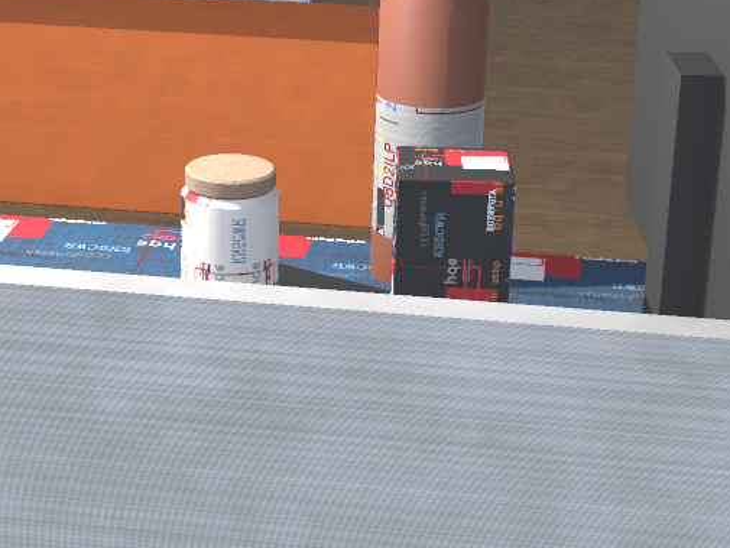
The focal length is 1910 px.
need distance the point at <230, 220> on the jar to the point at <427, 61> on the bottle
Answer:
Roughly 22.1 cm.
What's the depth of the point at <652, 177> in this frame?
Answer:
Roughly 139 cm.
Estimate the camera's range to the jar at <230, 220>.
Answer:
Roughly 139.6 cm.
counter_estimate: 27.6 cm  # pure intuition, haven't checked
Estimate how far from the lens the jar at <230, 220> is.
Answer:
Roughly 139.6 cm.
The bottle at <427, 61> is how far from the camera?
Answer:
Roughly 149.9 cm.
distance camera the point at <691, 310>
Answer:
Roughly 121.1 cm.
